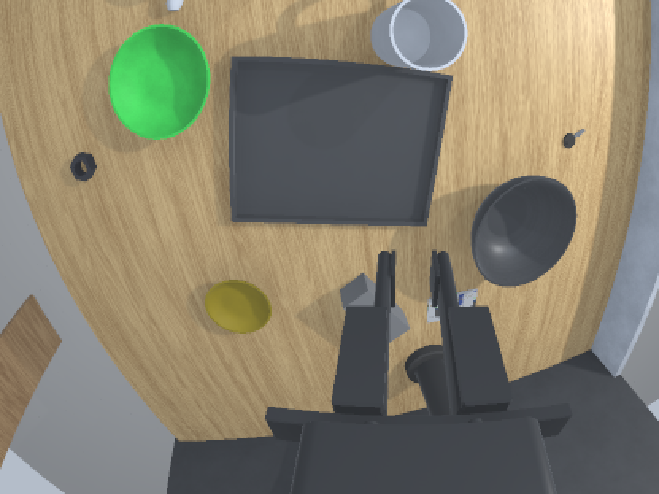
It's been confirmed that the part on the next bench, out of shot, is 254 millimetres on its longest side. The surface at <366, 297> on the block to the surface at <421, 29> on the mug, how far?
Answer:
I'd say 345 millimetres.
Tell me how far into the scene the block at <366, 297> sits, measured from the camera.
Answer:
478 millimetres.
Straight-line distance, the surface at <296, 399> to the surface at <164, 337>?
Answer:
Just about 268 millimetres.
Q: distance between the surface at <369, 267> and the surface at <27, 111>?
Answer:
That's roughly 545 millimetres.
